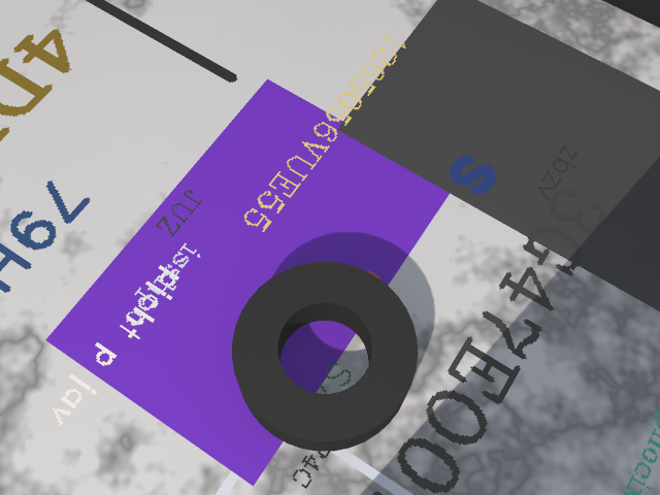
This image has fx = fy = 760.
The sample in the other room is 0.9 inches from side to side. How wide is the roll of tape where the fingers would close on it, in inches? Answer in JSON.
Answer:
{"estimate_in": 2.4}
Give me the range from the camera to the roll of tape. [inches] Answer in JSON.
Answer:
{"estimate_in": 10.4}
